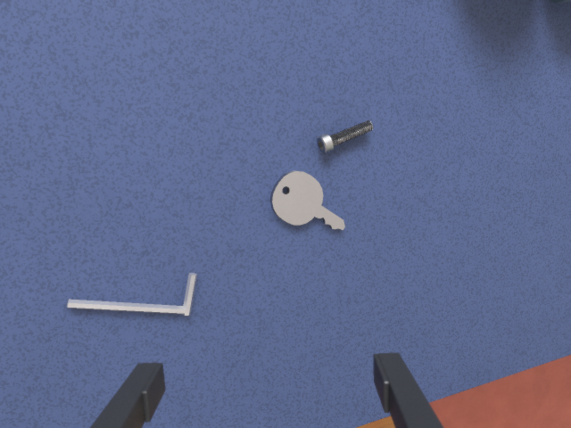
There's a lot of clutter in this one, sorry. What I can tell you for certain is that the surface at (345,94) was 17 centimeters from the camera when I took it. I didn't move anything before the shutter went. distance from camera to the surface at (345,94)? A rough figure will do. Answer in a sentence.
The range from the camera to the surface at (345,94) is 17 centimeters.
